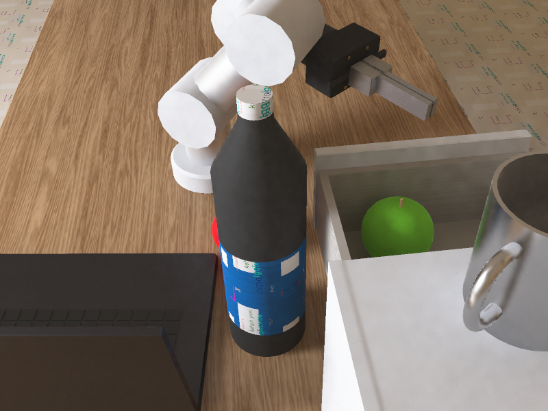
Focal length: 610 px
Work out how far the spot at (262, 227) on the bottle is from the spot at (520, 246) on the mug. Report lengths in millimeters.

Roughly 245 mm.

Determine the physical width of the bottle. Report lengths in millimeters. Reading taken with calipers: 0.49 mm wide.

That 0.49 mm doesn't fit this picture. I'd estimate 84 mm.

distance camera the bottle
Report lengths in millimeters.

Roughly 540 mm.

